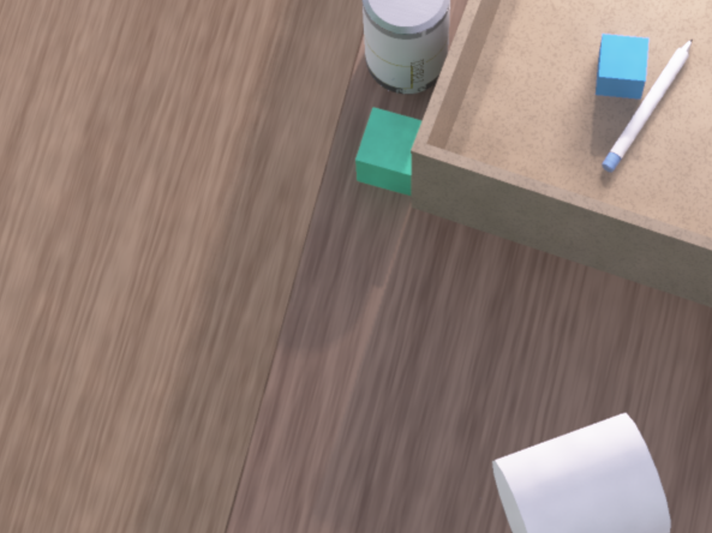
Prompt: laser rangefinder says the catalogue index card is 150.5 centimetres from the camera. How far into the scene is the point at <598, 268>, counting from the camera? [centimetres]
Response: 162.9 centimetres

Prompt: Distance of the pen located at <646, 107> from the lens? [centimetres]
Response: 165.9 centimetres

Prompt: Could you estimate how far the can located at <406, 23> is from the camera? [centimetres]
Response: 156.8 centimetres

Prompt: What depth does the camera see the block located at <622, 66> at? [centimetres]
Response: 164.2 centimetres

